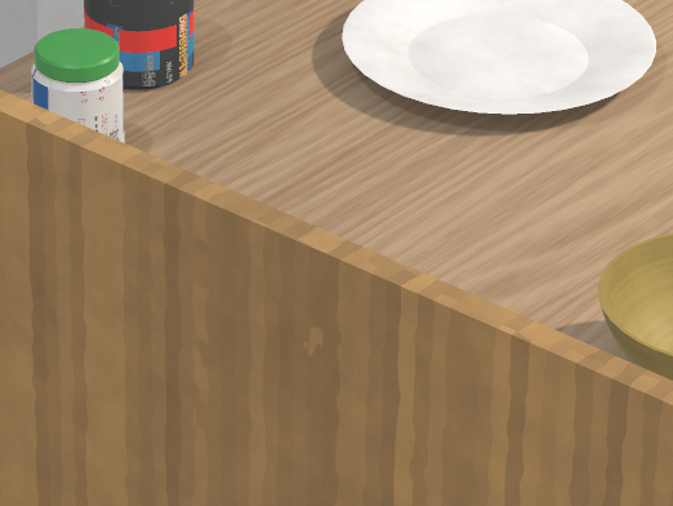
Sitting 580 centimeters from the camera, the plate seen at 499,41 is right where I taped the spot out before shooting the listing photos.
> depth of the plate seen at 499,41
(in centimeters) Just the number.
580
